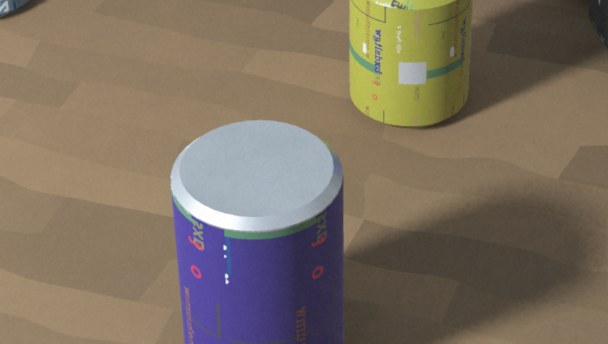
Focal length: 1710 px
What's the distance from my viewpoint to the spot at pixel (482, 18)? 101.2 centimetres.
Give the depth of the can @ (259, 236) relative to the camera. 70.9 centimetres.
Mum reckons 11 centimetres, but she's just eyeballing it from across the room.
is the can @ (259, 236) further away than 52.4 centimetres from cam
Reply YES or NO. YES.
